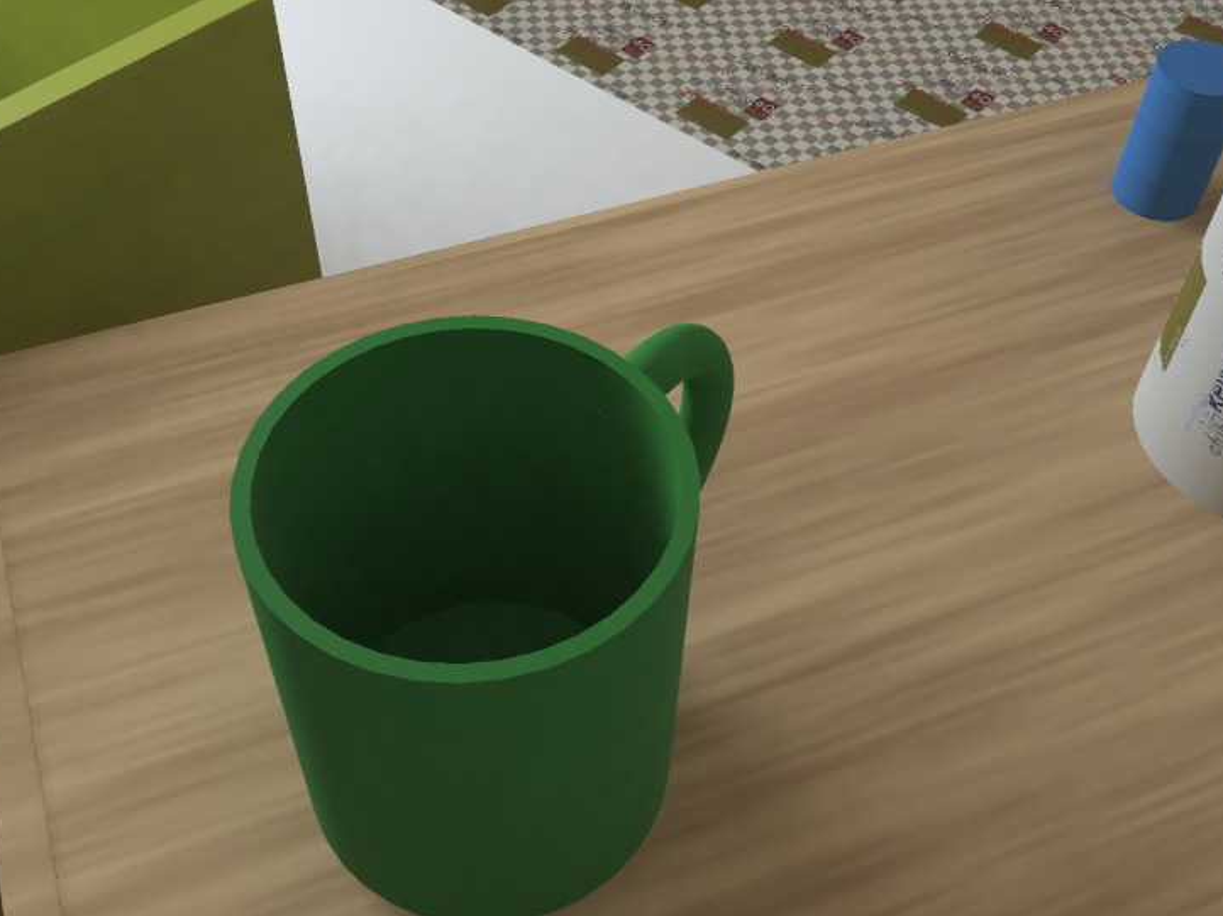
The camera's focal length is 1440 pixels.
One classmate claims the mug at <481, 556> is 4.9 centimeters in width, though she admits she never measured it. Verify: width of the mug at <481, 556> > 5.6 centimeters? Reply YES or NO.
YES.
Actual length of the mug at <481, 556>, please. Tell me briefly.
My estimate is 10.7 centimeters.
